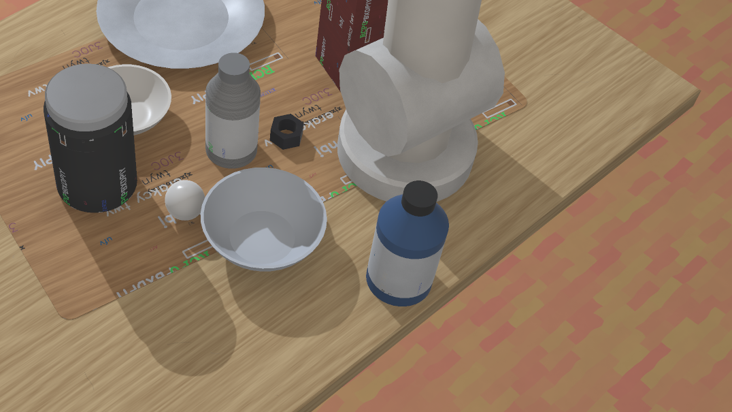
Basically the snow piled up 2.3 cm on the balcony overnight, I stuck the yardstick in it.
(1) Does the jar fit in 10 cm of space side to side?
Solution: yes
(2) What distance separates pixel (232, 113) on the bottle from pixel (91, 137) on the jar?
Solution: About 14.7 cm.
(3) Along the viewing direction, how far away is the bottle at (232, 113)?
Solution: About 107.5 cm from the camera.
